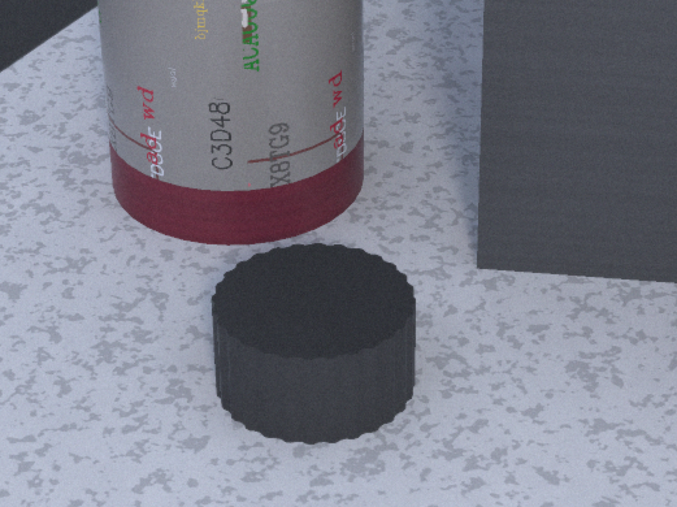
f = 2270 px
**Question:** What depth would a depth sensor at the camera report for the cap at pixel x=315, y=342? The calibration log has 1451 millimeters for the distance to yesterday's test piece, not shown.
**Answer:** 460 millimeters

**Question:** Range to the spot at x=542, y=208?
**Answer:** 509 millimeters

